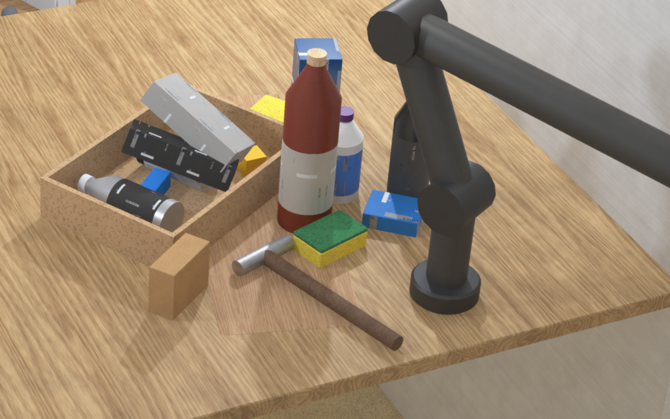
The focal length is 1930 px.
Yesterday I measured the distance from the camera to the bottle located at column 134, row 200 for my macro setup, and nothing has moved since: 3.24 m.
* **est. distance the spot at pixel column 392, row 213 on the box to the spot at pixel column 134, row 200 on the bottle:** 0.44 m.
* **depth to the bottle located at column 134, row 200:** 3.24 m.
